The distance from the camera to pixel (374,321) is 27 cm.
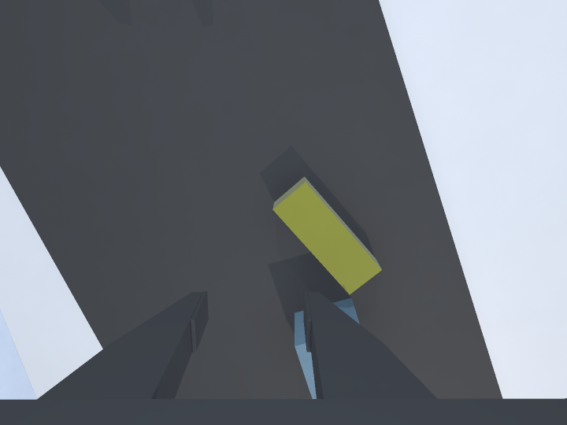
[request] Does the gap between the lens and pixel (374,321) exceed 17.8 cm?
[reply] Yep.
